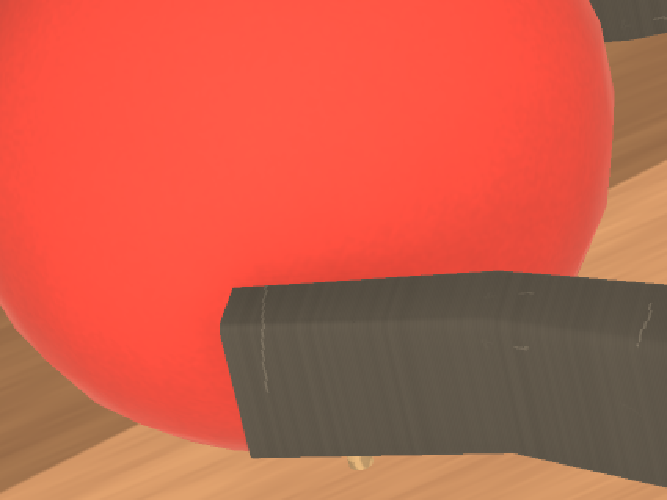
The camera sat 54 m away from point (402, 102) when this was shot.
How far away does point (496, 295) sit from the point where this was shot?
53.2 cm
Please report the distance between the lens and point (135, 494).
64.6 cm
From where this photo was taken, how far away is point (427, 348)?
53.2 cm
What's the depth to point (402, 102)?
That 54 m doesn't fit this picture. I'd estimate 54.2 cm.
